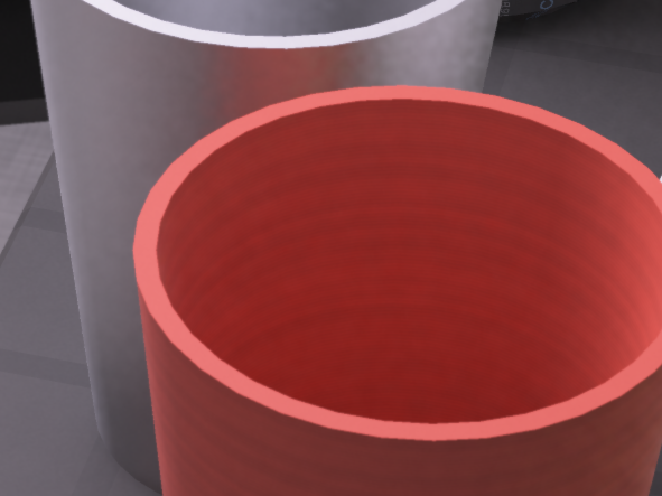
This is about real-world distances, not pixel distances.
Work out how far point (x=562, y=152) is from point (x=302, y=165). Roughly 0.036 m.
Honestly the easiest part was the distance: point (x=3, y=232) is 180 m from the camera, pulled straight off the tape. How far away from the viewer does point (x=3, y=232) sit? About 2.058 m, going by the photo. Is 180 m a typo?
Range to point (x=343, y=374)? Roughly 0.521 m.
